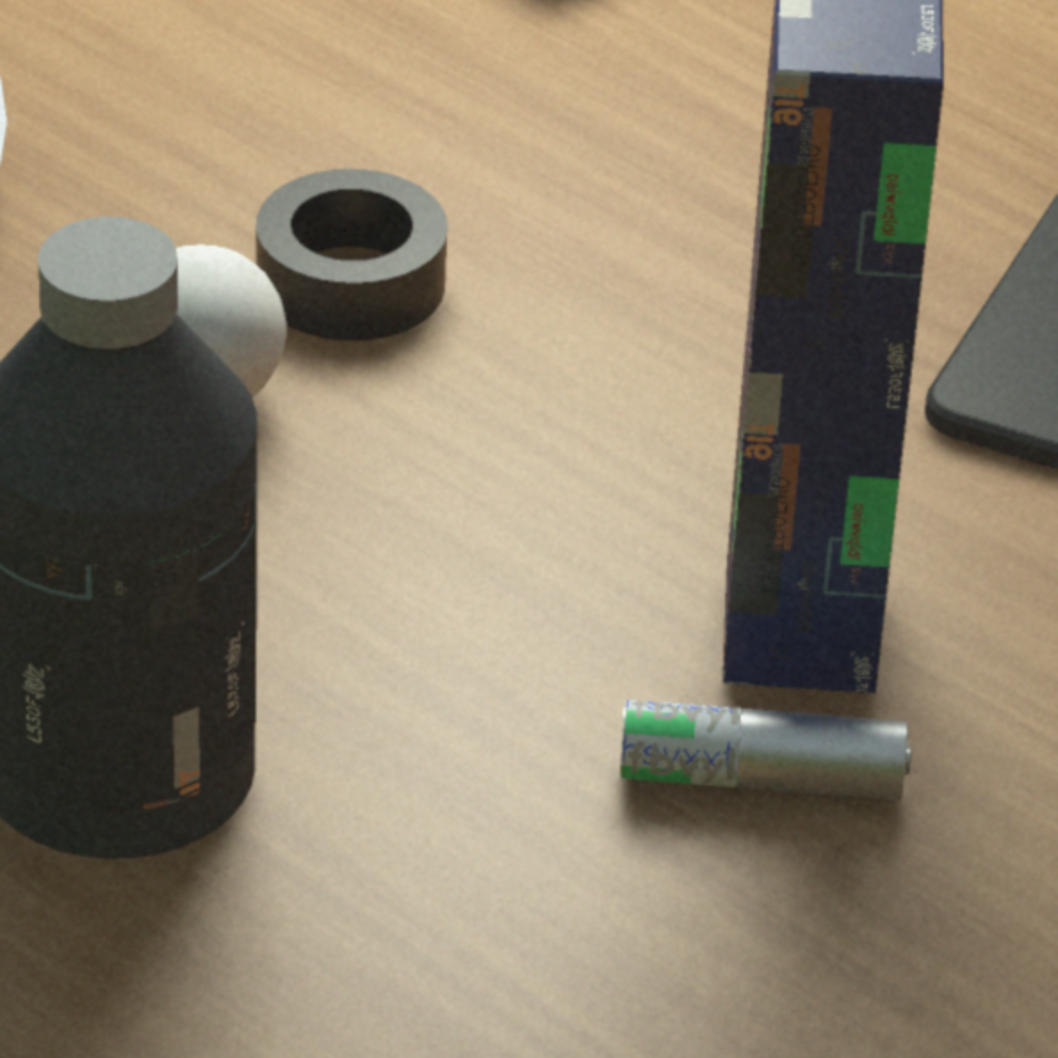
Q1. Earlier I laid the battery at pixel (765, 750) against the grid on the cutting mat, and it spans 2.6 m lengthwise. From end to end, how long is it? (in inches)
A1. I think there's been a mix-up: it looks like 2.6 inches, not 2.6 m.

